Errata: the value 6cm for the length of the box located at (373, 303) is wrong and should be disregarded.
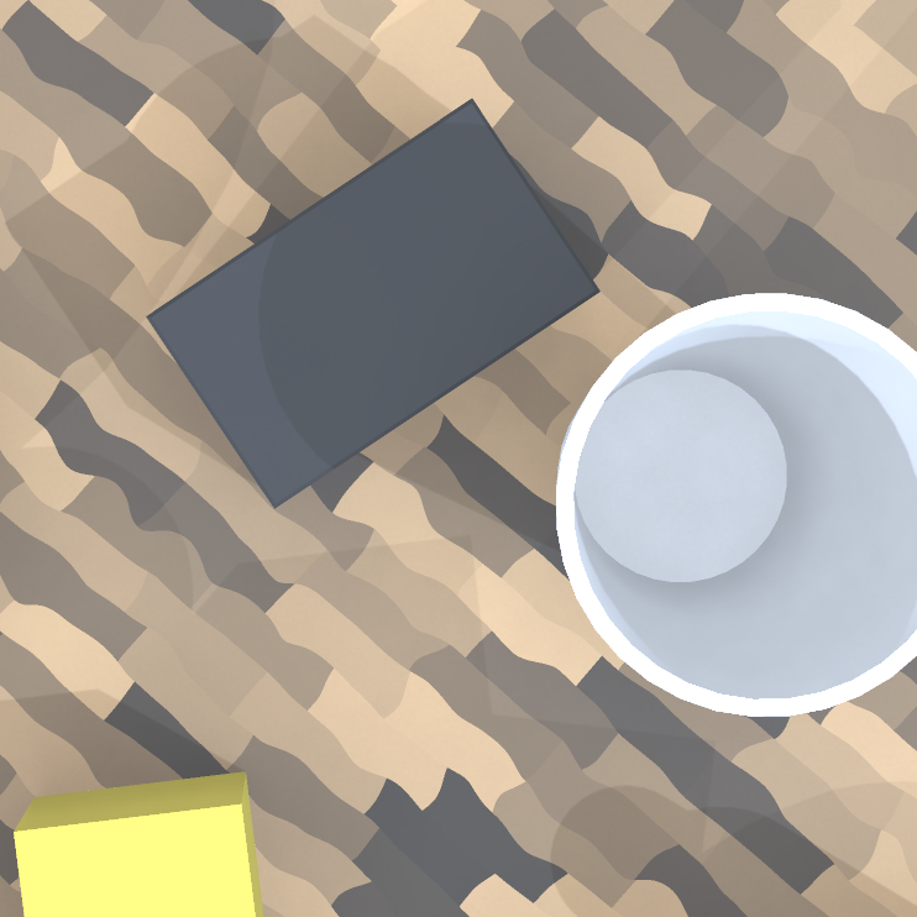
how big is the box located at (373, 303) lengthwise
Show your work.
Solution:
Depth ≈ 53.8 cm
Edge pixels: (210, 411), (535, 195)
Apparent span = √((535 - 210)² + (411 - 195)²) = 390 px
Focal length ≈ 2750 px
Physical span = depth × apparent span / focal length = 53.8 × 390 / 2750 = 7.6 cm
